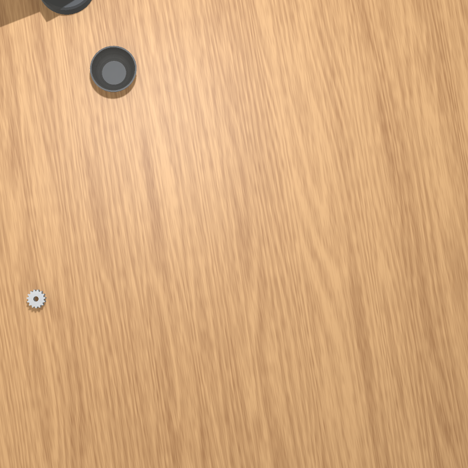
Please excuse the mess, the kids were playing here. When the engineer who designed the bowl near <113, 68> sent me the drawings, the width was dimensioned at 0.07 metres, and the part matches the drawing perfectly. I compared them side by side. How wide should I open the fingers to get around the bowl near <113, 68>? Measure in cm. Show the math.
Physical size ~ 7.0 cm (given)
No estimate is needed, so the answer is 7.0 cm.
